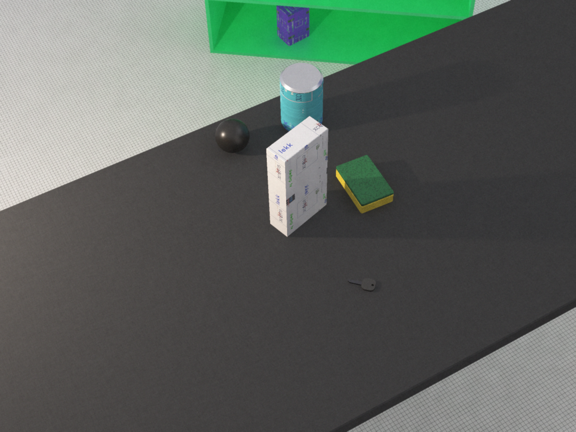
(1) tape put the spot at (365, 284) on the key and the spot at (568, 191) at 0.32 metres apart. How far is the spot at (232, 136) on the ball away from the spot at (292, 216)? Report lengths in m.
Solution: ~0.16 metres.
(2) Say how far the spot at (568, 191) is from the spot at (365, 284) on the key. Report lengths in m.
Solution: 0.32 metres.
